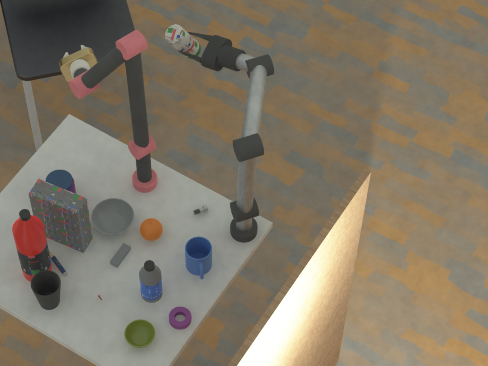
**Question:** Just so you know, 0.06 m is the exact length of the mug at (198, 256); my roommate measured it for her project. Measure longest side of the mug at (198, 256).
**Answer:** 0.06 m

